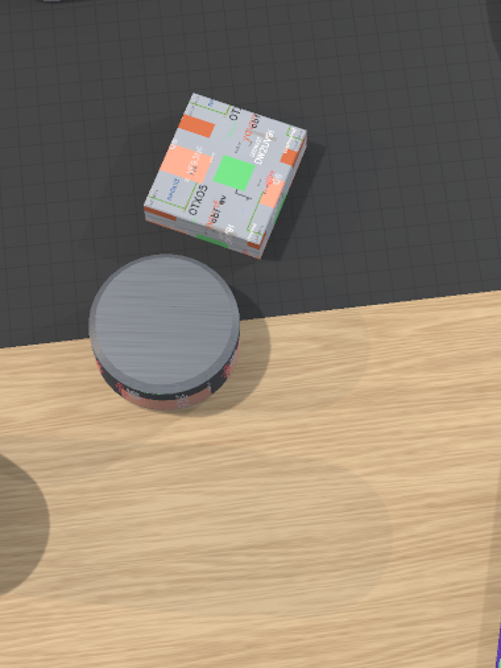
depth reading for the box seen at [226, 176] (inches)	49.4
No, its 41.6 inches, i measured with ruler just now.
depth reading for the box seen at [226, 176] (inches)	41.6
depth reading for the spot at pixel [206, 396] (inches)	40.4
